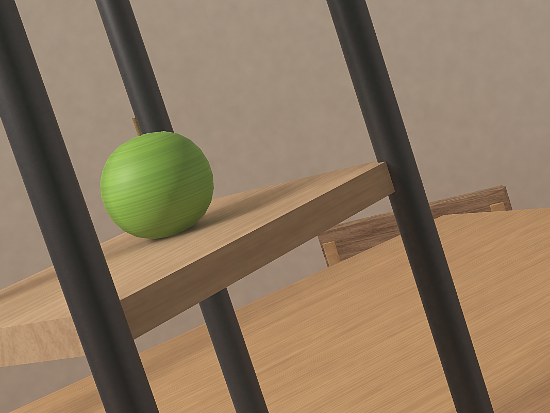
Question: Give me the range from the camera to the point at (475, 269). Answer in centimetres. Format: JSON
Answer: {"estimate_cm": 139.6}

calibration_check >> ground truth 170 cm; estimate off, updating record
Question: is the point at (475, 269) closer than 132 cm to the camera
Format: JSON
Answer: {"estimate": false}

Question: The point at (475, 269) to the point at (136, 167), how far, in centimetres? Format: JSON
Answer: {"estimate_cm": 100.5}

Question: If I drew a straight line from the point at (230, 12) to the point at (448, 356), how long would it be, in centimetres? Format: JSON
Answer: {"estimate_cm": 409.5}

